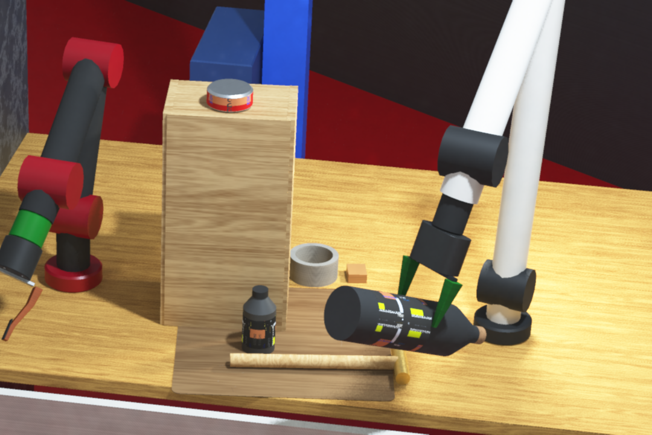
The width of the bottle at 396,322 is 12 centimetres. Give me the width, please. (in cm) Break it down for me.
Actual size = 12.0 cm, as given
No estimate is needed, so the answer is 12.0 cm.
